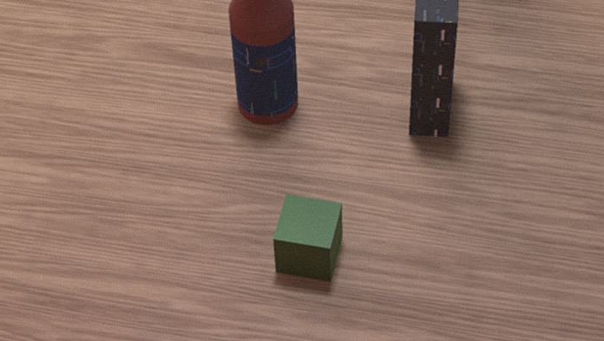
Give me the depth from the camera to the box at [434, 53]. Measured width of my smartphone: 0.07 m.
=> Around 1.4 m.
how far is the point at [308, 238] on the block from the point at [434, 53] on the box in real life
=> Around 0.24 m.
